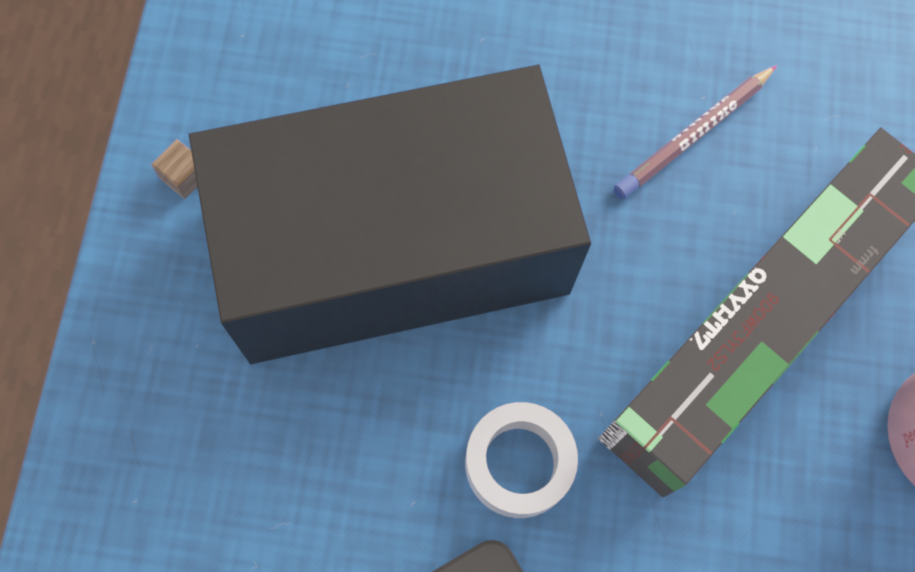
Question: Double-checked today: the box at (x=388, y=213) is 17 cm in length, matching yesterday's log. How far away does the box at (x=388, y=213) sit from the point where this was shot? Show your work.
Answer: Actual size = 17.0 cm (from the question)
Edges: (208, 251), (572, 179)
Apparent size = sqrt((572 - 208)^2 + (251 - 179)^2) = 371 px
Focal length: about 1050 px
Depth = focal length * actual size / apparent size = 1050 * 17.0 / 371 = 48.1 cm
